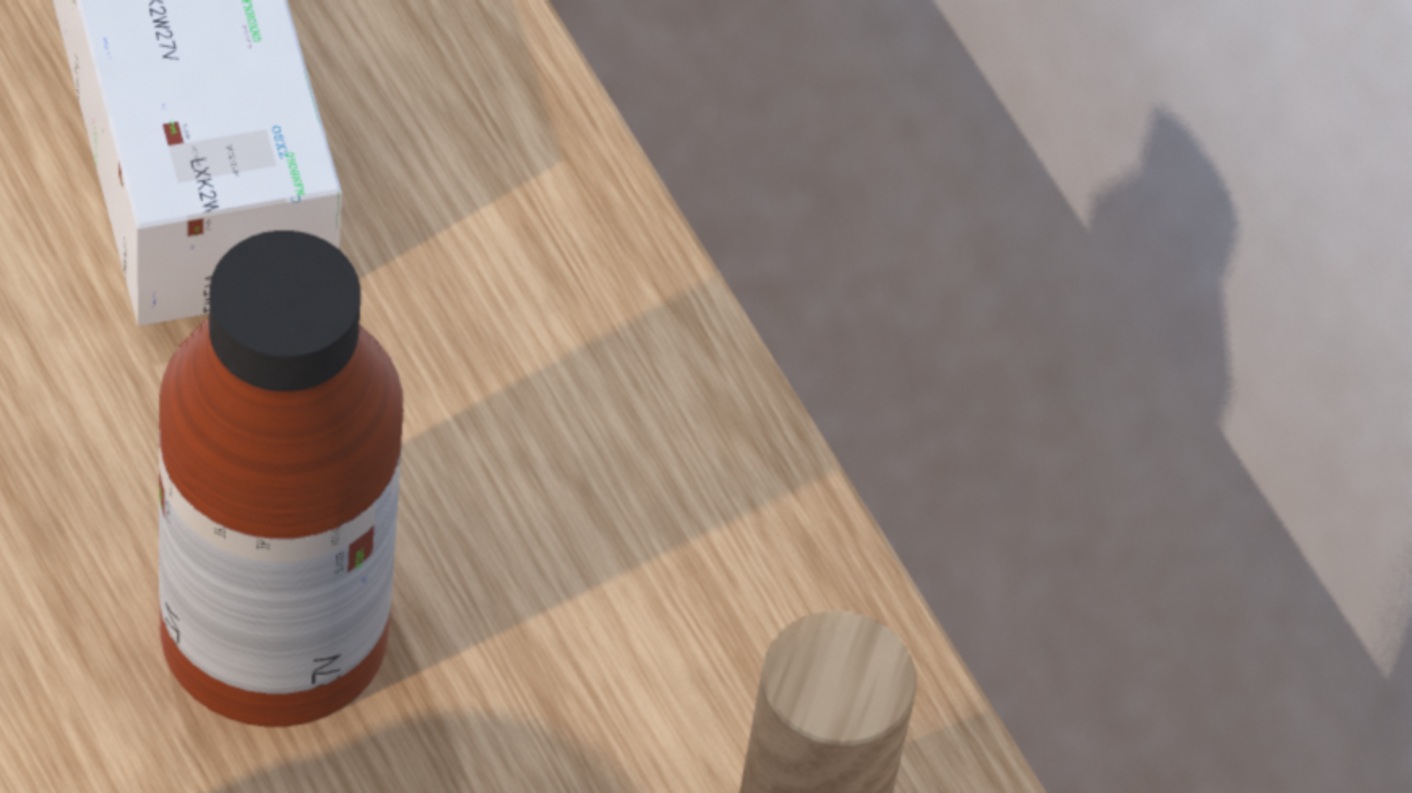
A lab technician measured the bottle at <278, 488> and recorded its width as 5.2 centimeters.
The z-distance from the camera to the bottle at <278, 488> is 120.5 centimeters.
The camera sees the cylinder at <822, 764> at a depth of 121 centimeters.
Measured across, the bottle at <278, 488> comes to 5.2 centimeters.
